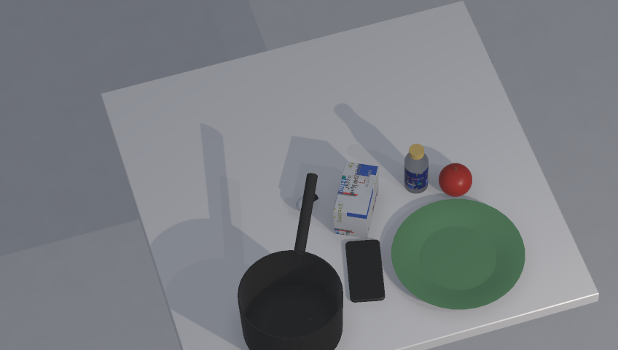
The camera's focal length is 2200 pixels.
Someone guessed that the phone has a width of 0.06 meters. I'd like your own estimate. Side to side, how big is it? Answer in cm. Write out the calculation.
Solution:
Depth ~ 431.8 cm
Edge pixels: (347, 272), (382, 269)
Size in pixels = sqrt((382 - 347)**2 + (272 - 269)**2) = 35 px
True size = depth * size in pixels / focal length = 431.8 * 35 / 2200 = 6.9 cm
